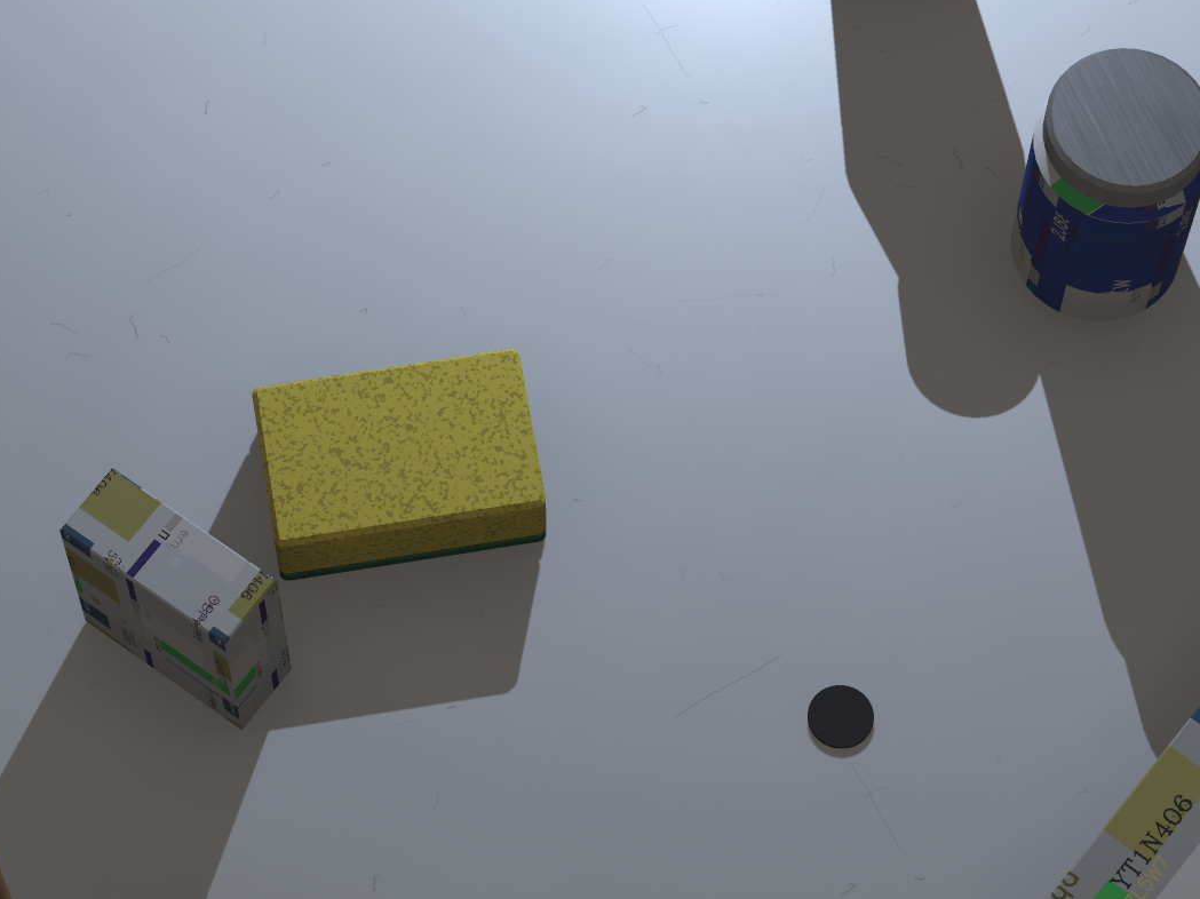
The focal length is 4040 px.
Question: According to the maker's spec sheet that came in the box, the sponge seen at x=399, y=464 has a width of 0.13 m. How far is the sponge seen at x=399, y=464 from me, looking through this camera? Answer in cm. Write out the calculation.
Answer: True span ~ 13.0 cm (given)
Opposite edges: (265, 485), (534, 443)
Apparent span = sqrt((534 - 265)**2 + (485 - 443)**2) = 272 px
Depth = focal length * true span / apparent span = 4040 * 13.0 / 272 = 193.1 cm
